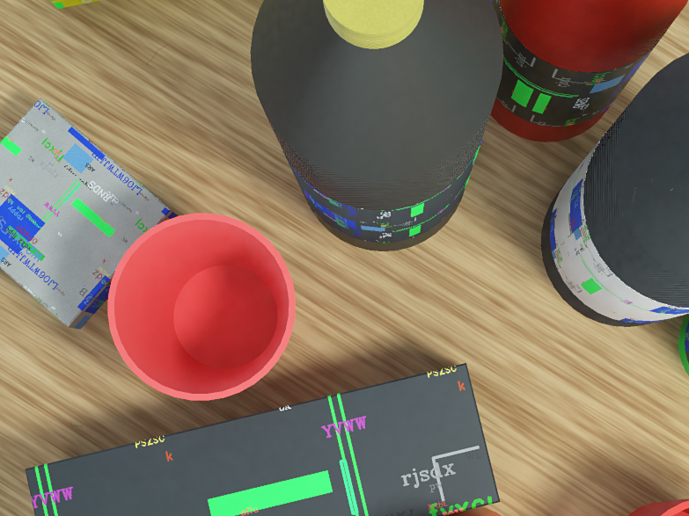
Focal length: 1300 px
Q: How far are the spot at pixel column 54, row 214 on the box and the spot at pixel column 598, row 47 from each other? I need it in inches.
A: 11.8 inches
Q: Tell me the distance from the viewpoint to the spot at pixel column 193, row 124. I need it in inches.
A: 27.1 inches
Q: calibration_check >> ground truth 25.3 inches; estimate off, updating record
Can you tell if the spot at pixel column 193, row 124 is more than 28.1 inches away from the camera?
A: no
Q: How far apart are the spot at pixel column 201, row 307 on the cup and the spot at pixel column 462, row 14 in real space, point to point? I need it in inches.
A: 10.8 inches
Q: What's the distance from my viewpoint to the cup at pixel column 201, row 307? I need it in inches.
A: 24.8 inches
